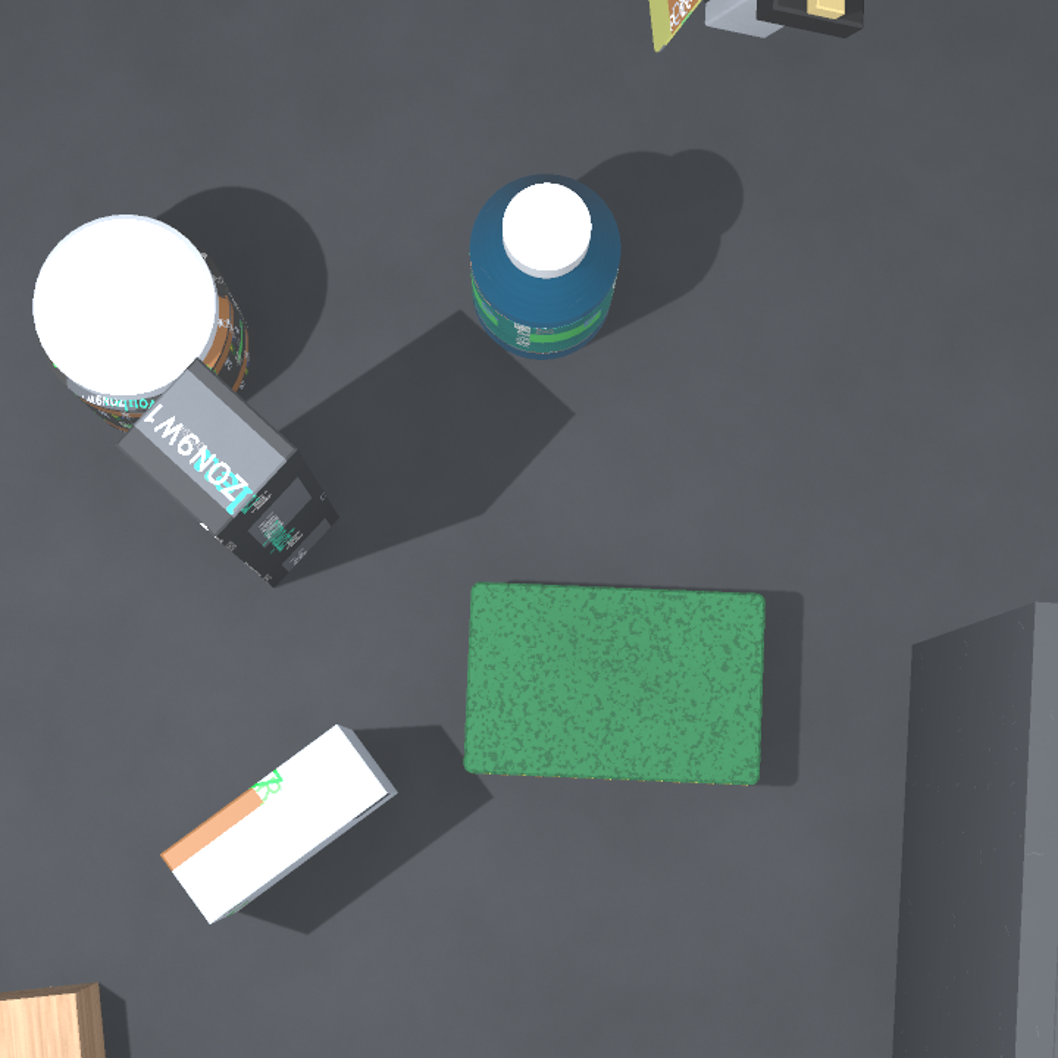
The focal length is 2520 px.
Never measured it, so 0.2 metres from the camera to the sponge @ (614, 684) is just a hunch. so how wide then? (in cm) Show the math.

Distance ≈ 91.8 cm
Edge pixels: (611, 778), (619, 588)
Apparent span = √((619 − 611)² + (778 − 588)²) = 190 px
Physical span = distance × apparent span / focal length = 91.8 × 190 / 2520 = 6.9 cm
